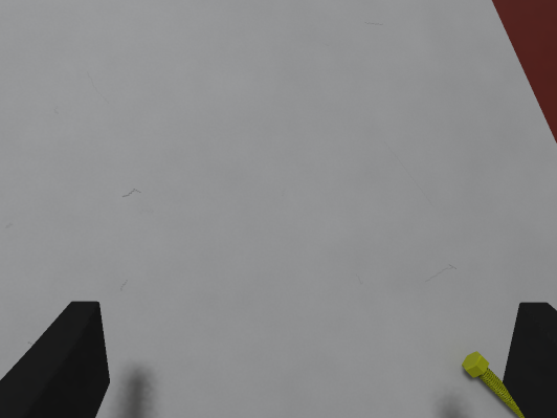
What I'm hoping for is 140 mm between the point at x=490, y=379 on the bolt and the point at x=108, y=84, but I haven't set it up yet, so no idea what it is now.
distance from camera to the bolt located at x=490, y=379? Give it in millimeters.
189 mm
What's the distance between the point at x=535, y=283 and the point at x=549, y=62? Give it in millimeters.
1704 mm
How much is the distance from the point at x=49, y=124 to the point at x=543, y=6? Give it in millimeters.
1932 mm
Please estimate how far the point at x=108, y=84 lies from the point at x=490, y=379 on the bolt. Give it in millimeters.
168 mm
